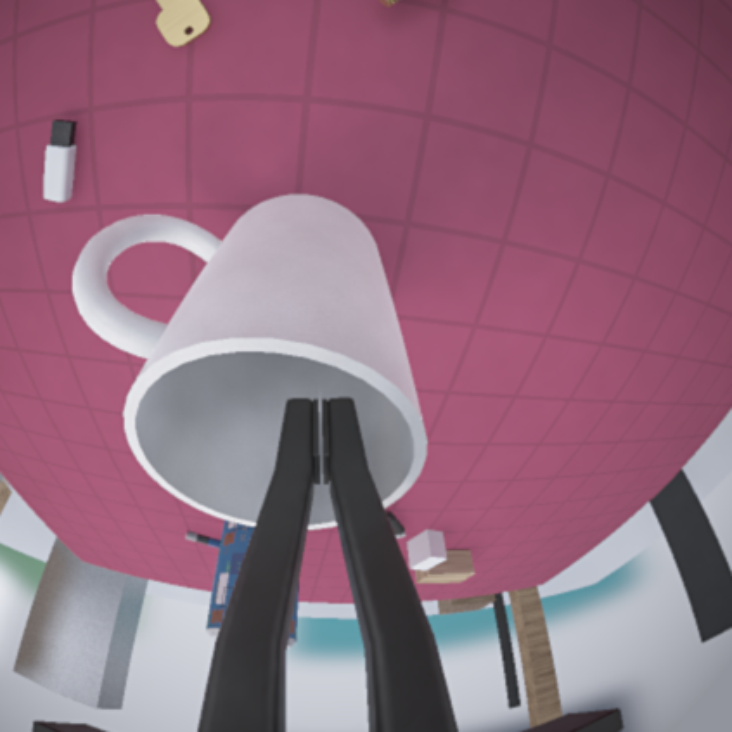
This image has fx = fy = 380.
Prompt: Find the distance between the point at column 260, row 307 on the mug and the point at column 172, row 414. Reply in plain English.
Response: That's roughly 5.6 centimetres.

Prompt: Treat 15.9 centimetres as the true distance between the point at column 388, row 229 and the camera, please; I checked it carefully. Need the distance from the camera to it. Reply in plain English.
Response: According to the information above, 15.9 centimetres.

